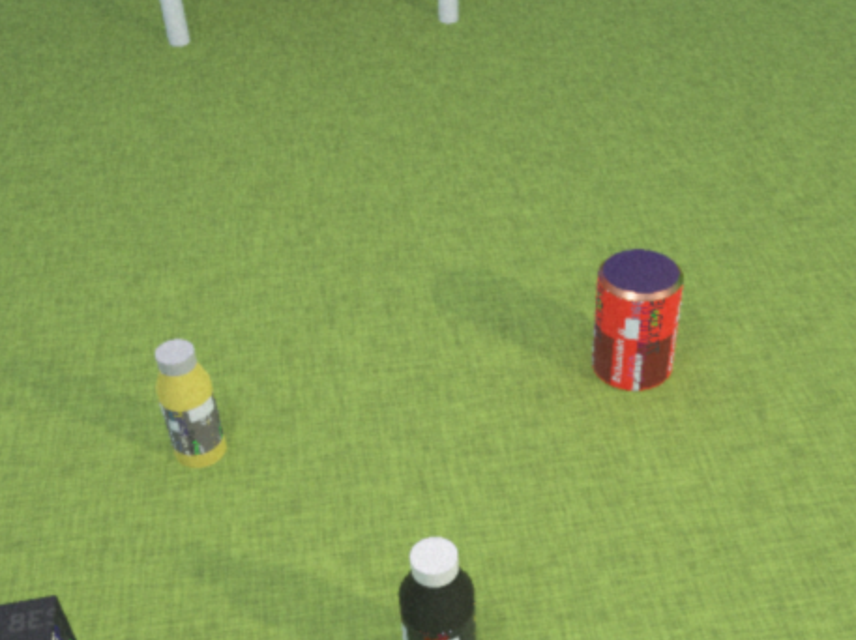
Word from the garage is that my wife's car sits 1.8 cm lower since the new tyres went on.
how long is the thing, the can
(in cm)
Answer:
I'd say 12.6 centimeters.
